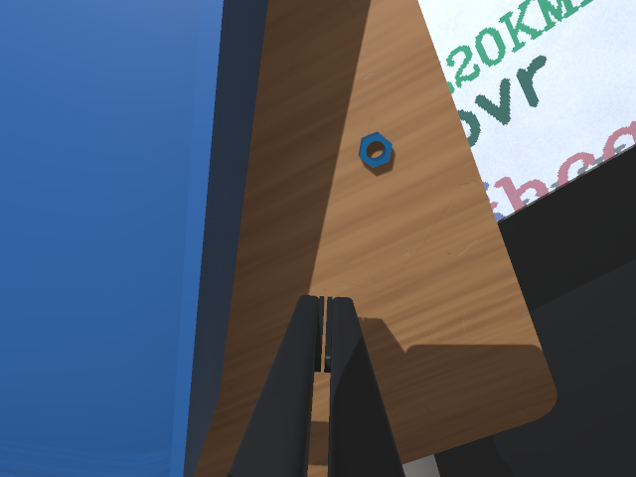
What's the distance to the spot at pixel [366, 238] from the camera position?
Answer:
Its depth is about 14.2cm.
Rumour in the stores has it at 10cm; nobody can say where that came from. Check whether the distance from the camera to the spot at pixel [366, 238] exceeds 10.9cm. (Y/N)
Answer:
Y
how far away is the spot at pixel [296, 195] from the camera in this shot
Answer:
It's about 13.6cm away.
